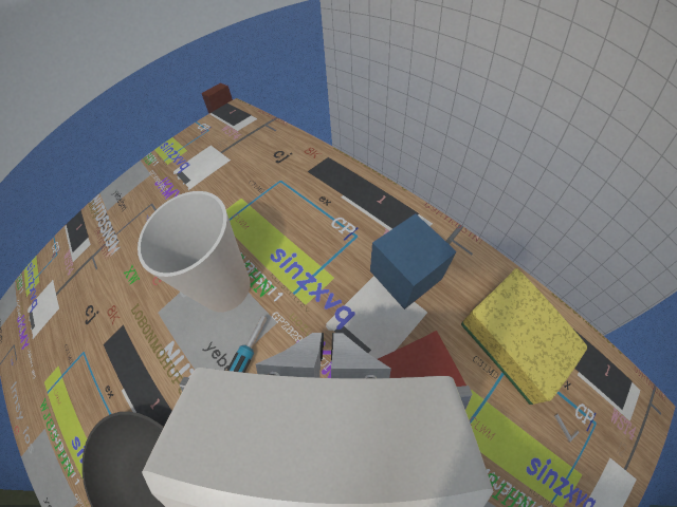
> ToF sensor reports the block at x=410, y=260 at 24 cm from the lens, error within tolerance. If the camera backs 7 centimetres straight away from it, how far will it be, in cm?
31
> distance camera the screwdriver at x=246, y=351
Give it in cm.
24.3
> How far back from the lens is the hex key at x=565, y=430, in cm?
19
